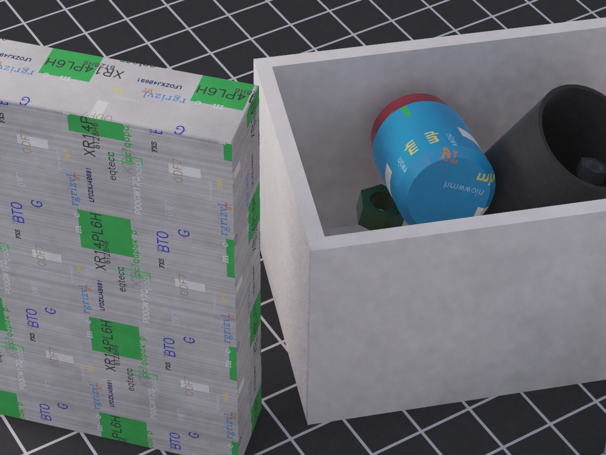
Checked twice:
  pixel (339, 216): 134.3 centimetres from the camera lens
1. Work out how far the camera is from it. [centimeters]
134.3 centimetres
